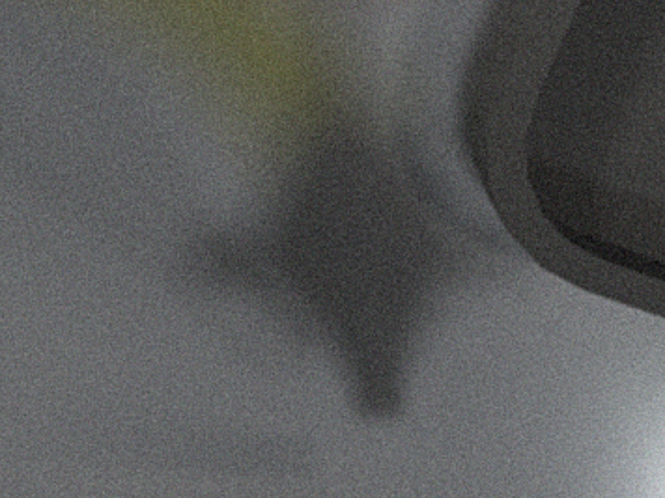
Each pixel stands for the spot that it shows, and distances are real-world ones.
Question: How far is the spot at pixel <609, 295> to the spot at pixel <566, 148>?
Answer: 2.8 centimeters

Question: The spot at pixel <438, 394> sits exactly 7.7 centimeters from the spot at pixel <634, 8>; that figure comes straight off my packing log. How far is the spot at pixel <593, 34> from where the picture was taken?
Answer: 12.5 centimeters

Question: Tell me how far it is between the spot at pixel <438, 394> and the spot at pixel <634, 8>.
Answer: 7.7 centimeters

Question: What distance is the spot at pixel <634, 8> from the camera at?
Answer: 12.4 centimeters

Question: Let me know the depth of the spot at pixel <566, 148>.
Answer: 13.2 centimeters

